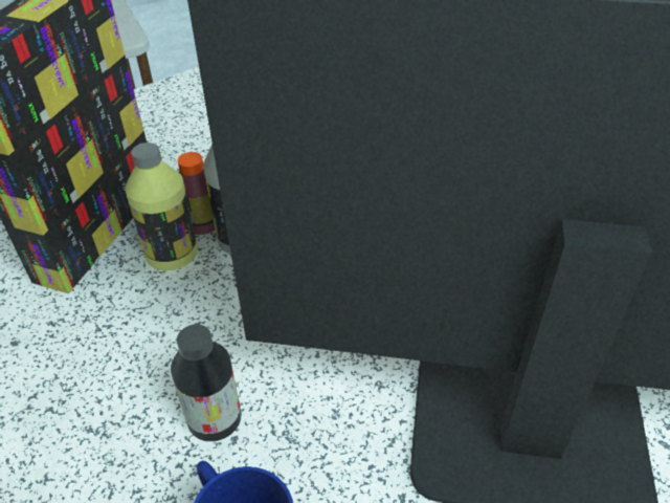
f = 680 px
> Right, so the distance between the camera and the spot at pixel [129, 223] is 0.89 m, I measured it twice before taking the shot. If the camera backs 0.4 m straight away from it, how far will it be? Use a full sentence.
That would be 1.29 m.
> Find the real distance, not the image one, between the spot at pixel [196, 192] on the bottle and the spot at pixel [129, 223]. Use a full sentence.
The straight-line distance between the spot at pixel [196, 192] on the bottle and the spot at pixel [129, 223] is 0.126 m.
